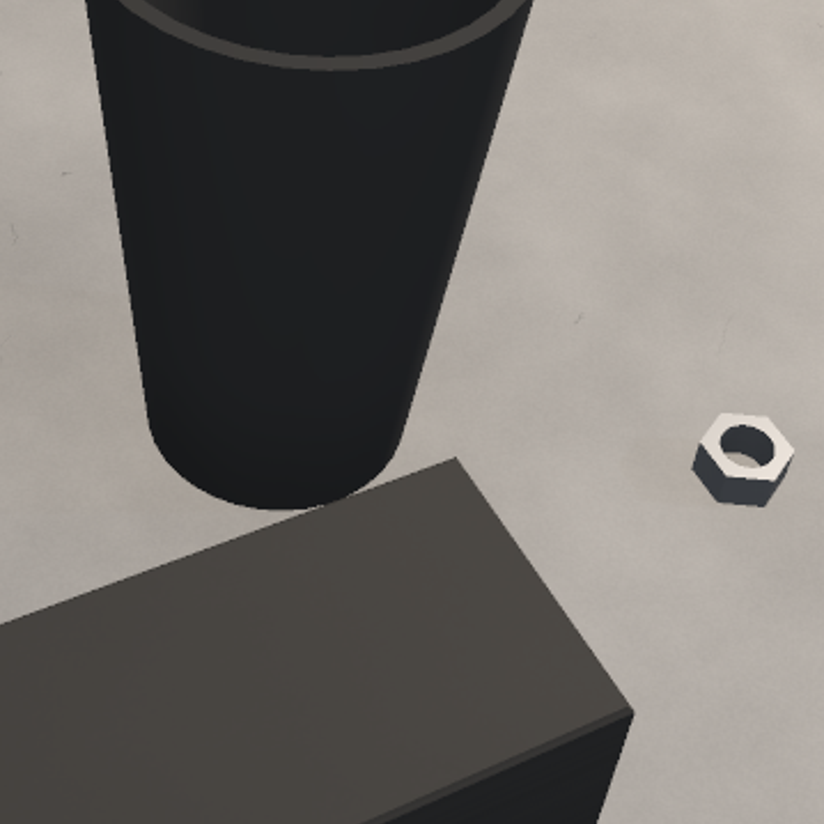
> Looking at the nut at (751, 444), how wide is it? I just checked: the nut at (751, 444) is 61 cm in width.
It looks closer to 1.7 cm, so I'd double-check that 61 cm.
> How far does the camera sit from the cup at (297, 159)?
28.9 cm
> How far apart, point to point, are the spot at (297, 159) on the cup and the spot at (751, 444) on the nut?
13.5 cm
